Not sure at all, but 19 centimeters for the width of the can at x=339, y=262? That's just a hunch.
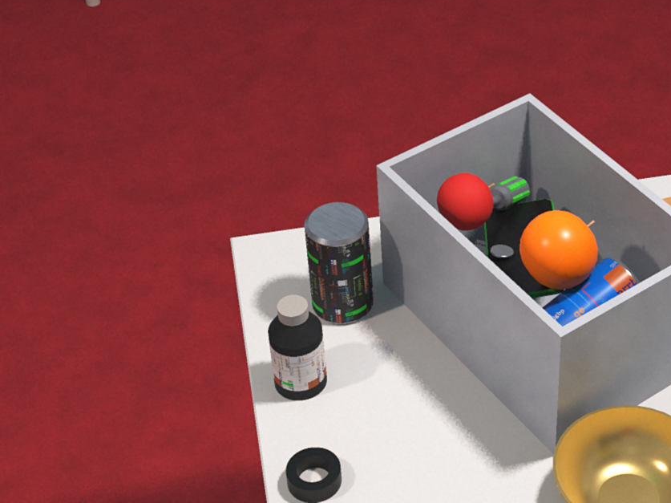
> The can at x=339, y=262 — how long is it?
~13 centimeters
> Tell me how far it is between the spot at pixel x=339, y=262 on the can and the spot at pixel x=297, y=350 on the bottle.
~11 centimeters
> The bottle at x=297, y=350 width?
~5 centimeters
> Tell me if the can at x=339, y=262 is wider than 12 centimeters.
No
